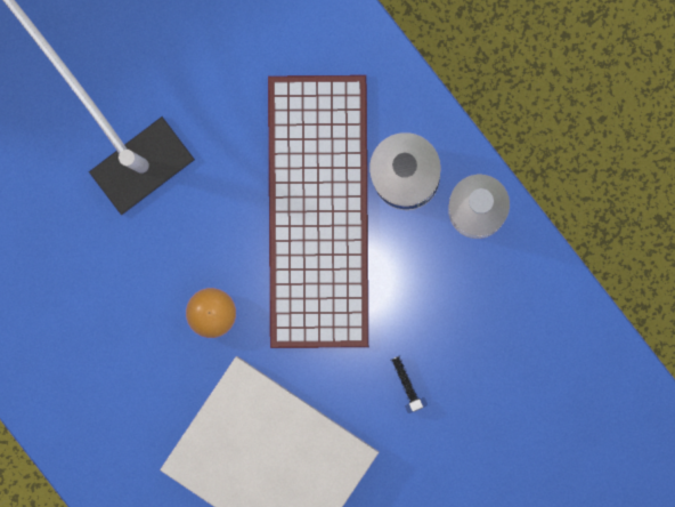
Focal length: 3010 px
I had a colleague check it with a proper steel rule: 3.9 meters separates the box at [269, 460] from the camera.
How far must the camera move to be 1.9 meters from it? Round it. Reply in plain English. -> Going by the figure you gave, it's 2 meters.
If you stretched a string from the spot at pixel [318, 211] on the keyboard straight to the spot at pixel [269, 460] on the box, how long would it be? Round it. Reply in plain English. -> The vector from the spot at pixel [318, 211] on the keyboard to the spot at pixel [269, 460] on the box has a length of 0.3 meters.
